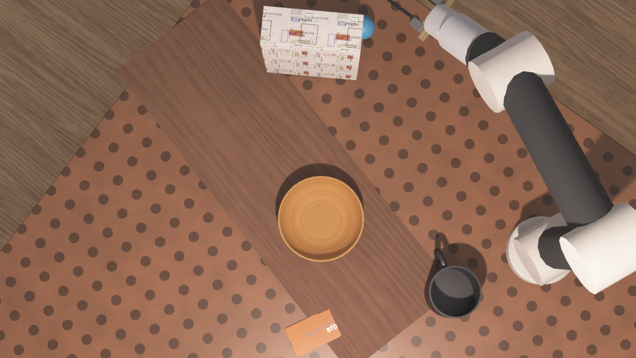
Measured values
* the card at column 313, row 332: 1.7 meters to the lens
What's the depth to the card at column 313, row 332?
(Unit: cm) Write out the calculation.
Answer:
Depth ≈ 170.0 cm (from the question)
There's nothing to calculate: the depth is 170.0 cm.
